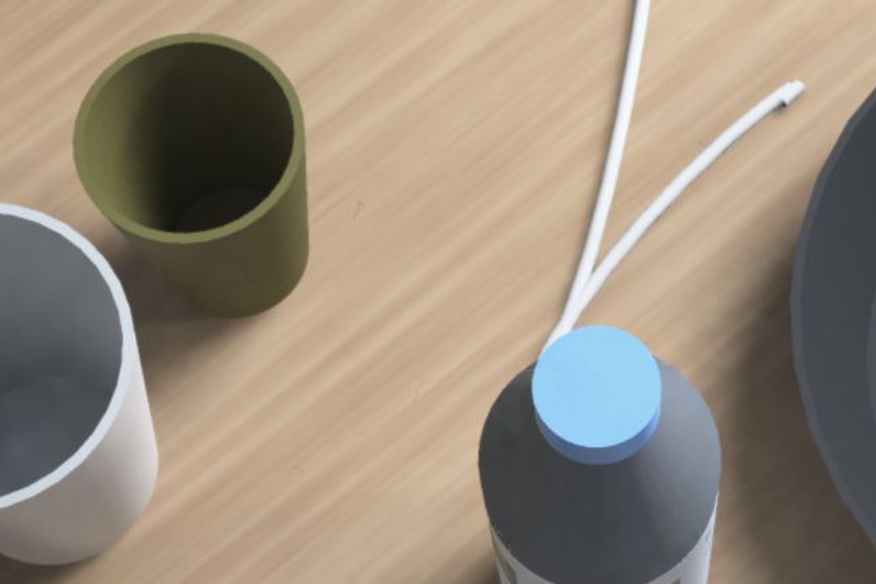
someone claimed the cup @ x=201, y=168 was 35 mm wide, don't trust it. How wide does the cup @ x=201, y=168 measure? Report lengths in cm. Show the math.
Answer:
Depth ~ 67.0 cm
Edge pixels: (116, 61), (306, 263)
Apparent span = sqrt((306 - 116)**2 + (263 - 61)**2) = 277 px
Focal length ~ 2230 px
True span = depth * apparent span / focal length = 67.0 * 277 / 2230 = 8.3 cm
